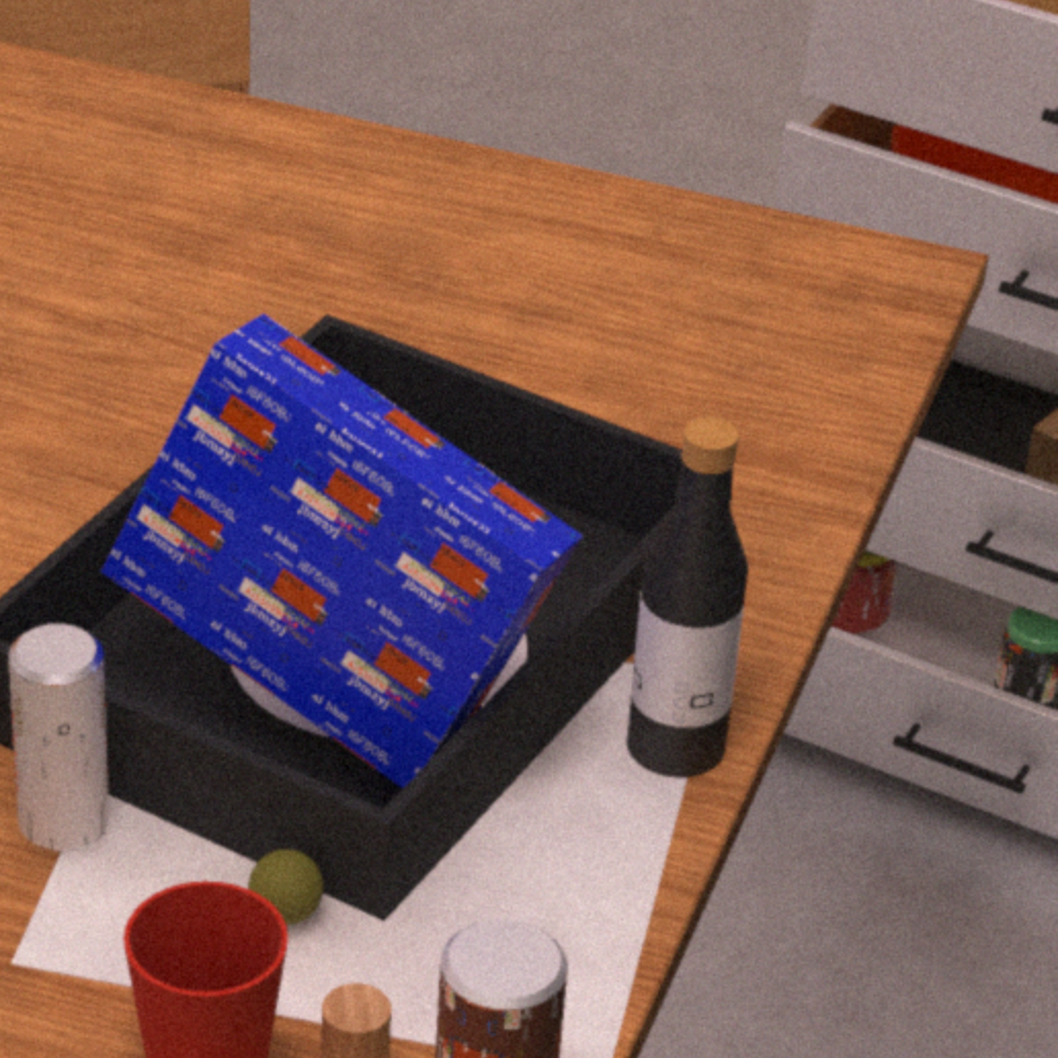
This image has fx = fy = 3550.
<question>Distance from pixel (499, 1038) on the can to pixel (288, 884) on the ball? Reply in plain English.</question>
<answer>Estimated: 0.21 m.</answer>
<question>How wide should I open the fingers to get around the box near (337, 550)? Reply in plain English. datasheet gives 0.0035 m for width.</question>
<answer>That 0.0035 m doesn't fit this picture. I'd estimate 0.23 m.</answer>
